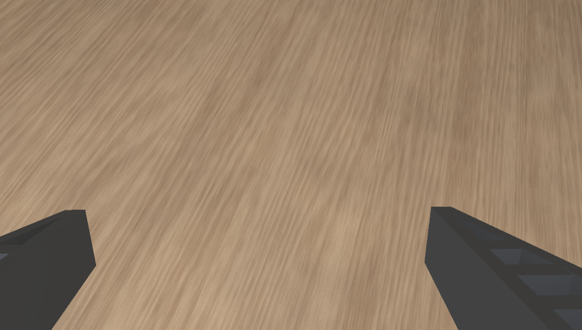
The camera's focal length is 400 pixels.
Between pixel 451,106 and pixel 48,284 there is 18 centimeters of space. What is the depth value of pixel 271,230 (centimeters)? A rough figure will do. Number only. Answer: 15
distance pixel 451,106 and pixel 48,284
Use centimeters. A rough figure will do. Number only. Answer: 18
